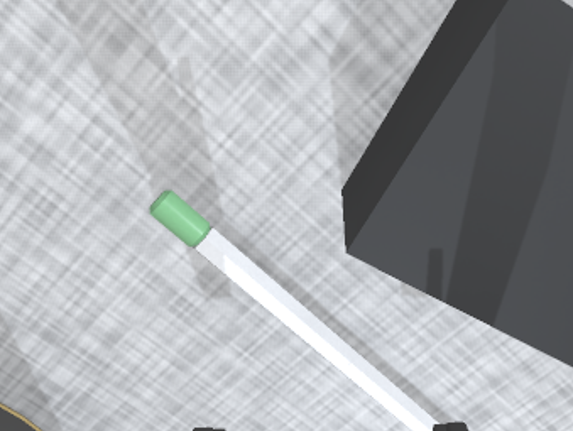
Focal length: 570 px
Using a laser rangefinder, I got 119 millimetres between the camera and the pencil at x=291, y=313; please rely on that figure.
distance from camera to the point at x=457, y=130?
80 millimetres.

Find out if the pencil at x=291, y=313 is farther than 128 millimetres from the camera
No.

